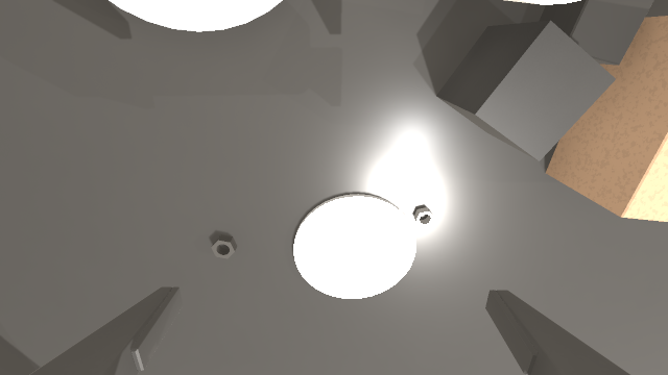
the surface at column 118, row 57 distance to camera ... 20 centimeters
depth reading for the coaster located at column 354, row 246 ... 26 centimeters
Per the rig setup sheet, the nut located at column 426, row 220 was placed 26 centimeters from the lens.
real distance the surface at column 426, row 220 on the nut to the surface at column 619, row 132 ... 13 centimeters
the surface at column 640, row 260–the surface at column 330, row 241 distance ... 28 centimeters
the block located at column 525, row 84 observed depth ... 16 centimeters
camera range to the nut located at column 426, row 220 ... 26 centimeters
